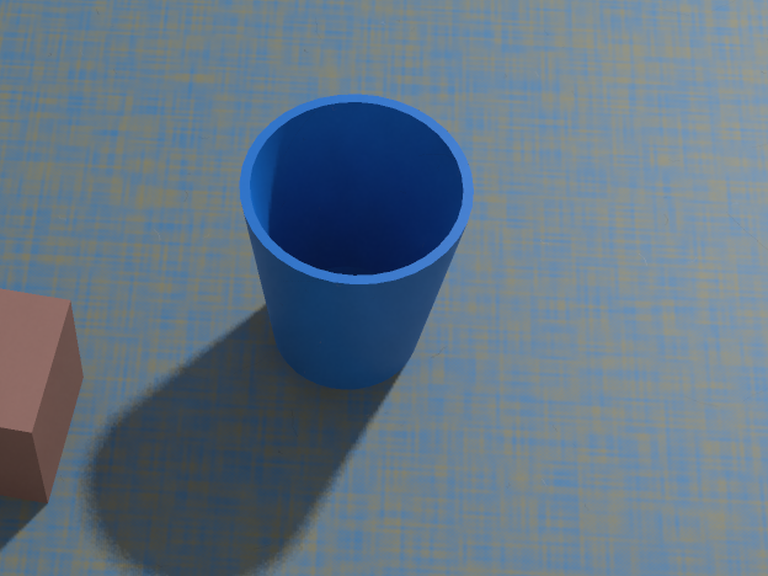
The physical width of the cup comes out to 63 millimeters.
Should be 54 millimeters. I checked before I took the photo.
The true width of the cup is 54 millimeters.
